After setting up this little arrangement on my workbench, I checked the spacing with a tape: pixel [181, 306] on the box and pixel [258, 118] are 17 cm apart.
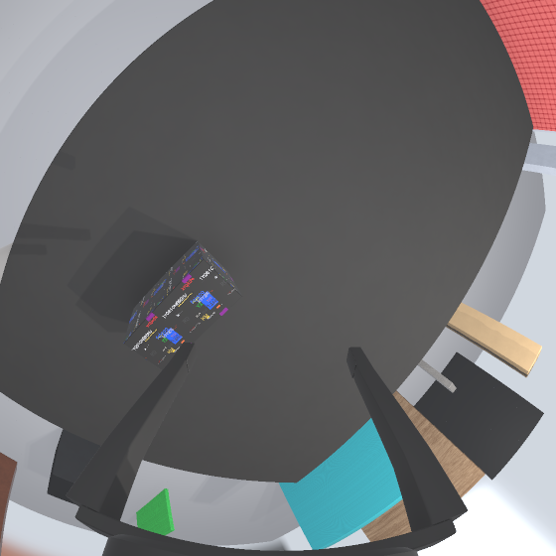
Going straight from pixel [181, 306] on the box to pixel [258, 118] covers 17 cm.
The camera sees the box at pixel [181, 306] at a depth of 17 cm.
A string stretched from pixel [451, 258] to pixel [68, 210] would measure 51 cm.
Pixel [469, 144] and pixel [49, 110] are 119 cm apart.
